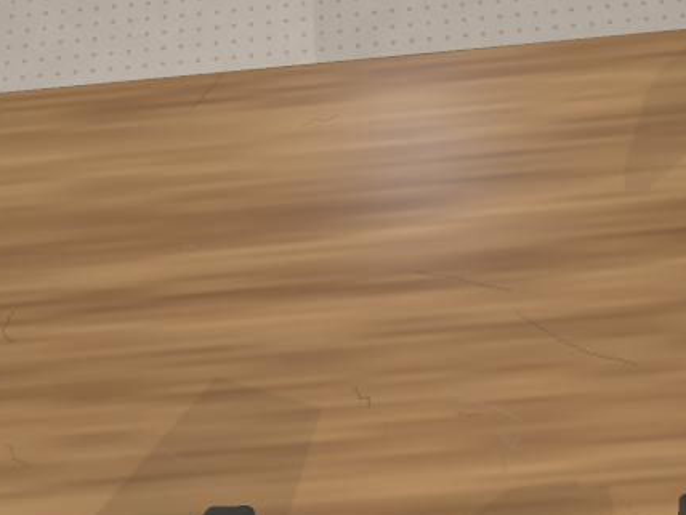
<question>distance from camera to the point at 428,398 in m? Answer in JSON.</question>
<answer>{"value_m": 0.158}</answer>
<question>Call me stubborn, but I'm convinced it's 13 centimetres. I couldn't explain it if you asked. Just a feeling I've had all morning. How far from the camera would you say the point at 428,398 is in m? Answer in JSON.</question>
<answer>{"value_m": 0.158}</answer>
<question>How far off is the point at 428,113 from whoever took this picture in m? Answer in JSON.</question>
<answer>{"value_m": 0.18}</answer>
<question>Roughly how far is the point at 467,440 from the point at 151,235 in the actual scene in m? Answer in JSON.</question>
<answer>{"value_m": 0.119}</answer>
